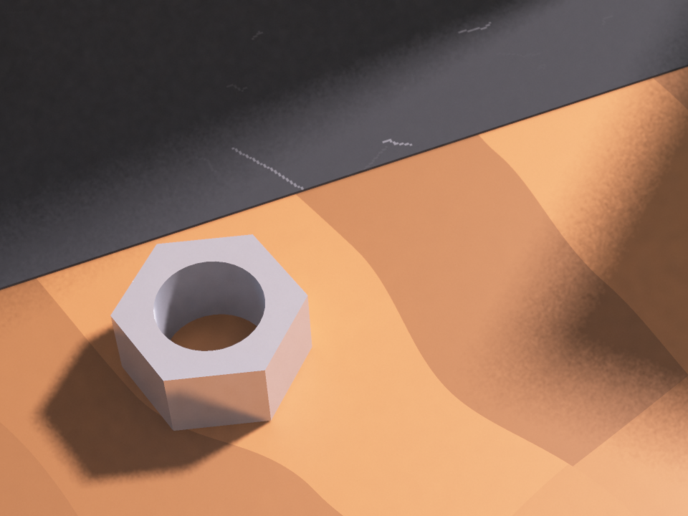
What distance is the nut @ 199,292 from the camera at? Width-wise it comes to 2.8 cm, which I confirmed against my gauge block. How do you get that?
Physical size = 2.8 cm (given)
Endpoints: (116, 342), (310, 322)
Size in pixels = sqrt((310 - 116)^2 + (342 - 322)^2) = 195 px
Focal length ≈ 1850 px
Depth = focal length * physical size / size in pixels = 1850 * 2.8 / 195 = 26.6 cm
